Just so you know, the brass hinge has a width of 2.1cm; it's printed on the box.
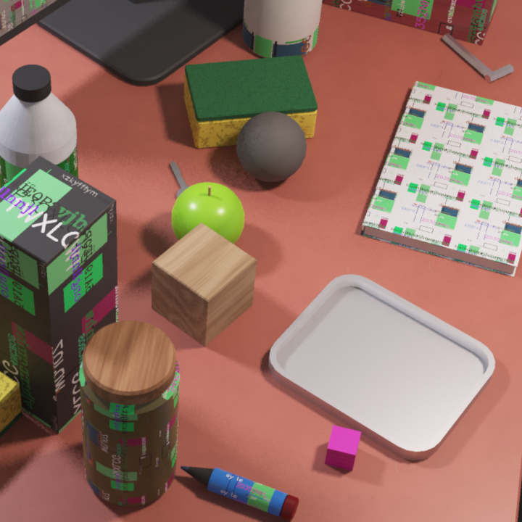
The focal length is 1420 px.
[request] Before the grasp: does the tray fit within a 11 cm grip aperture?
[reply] nope
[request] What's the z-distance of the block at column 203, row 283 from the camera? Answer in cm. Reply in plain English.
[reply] Along the camera's viewing axis, the block at column 203, row 283 is 111.6 cm out.
